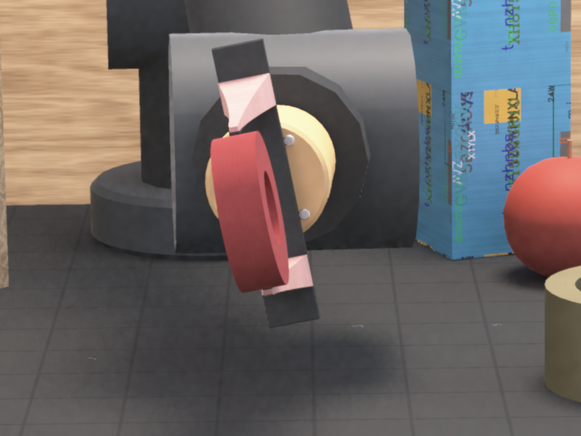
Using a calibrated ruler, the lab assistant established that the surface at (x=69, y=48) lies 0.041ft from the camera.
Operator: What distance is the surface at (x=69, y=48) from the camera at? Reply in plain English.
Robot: 0.041ft can't be right. It looks like about 7ft.
